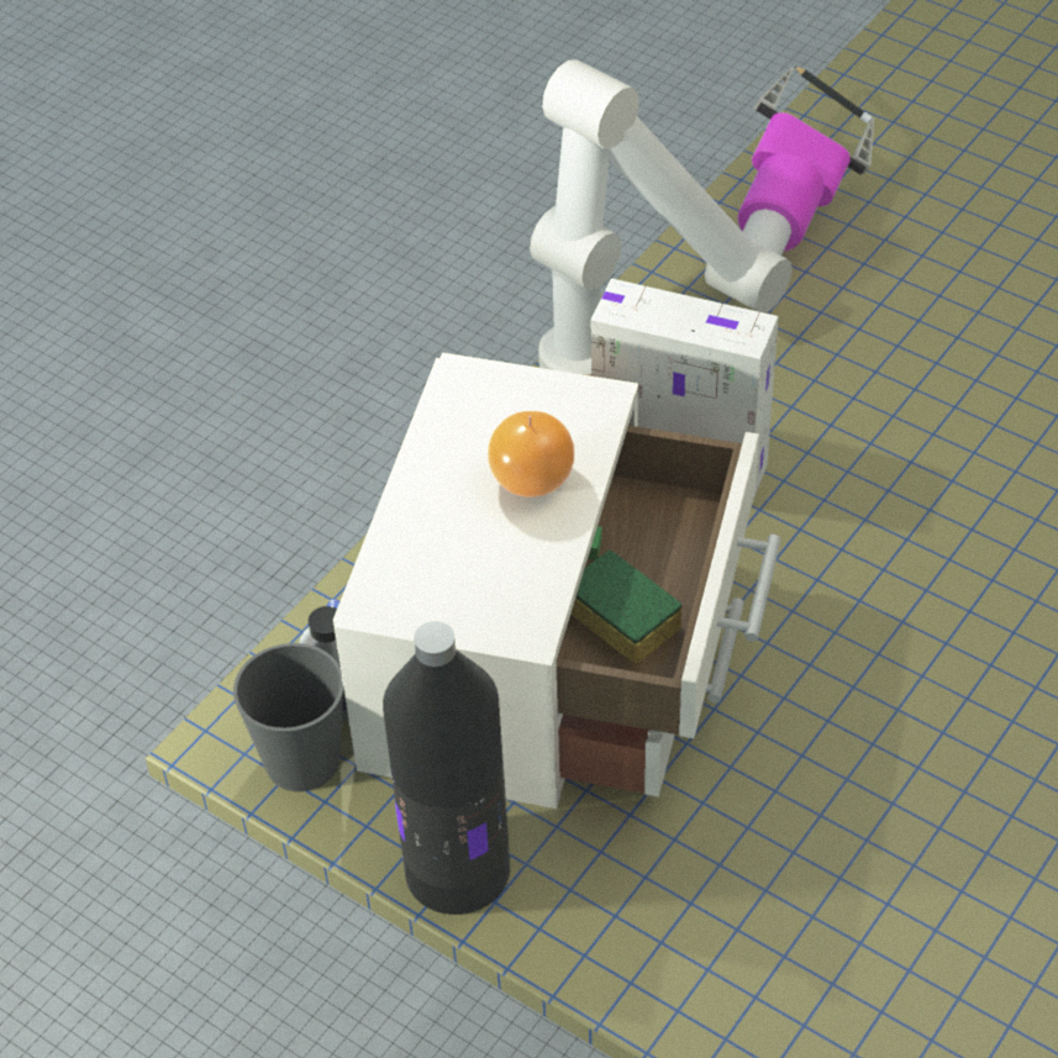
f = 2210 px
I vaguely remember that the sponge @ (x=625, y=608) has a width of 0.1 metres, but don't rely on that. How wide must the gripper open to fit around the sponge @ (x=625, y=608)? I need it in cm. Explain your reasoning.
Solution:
Depth ~ 184.5 cm
Endpoints: (583, 575), (666, 640)
Size in pixels = sqrt((666 - 583)**2 + (640 - 575)**2) = 105 px
Real size = depth * size in pixels / focal length = 184.5 * 105 / 2210 = 8.8 cm
